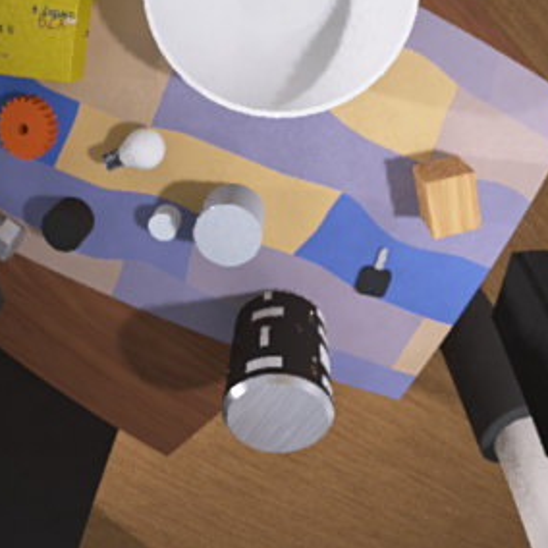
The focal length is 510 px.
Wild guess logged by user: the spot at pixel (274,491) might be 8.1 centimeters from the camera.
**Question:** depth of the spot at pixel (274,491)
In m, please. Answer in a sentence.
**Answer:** The spot at pixel (274,491) has a depth from the camera of 1.579 meters.

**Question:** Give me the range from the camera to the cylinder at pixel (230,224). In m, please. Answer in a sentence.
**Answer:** The distance between the lens and the cylinder at pixel (230,224) is 0.335 meters.

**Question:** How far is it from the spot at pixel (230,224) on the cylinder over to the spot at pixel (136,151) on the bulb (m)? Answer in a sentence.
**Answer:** Measured in 3D, the distance from the spot at pixel (230,224) on the cylinder to the spot at pixel (136,151) on the bulb is 0.081 meters.

